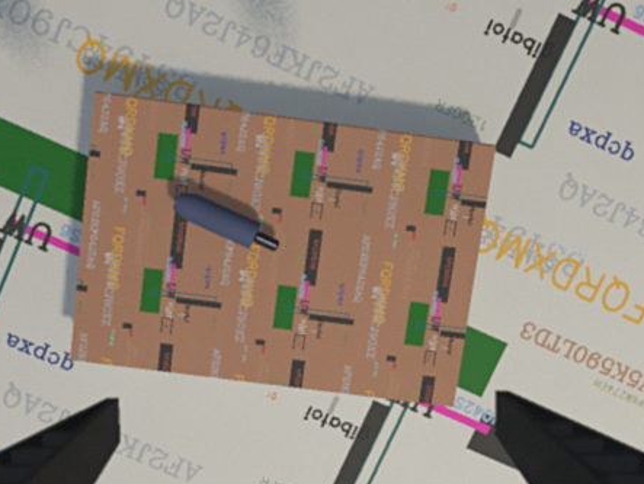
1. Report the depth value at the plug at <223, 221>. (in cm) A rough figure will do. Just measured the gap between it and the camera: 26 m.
26 m can't be right. It looks like about 26 cm.
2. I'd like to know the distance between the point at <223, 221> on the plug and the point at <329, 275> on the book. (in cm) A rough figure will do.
5 cm
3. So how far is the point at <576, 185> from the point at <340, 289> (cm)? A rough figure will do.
13 cm
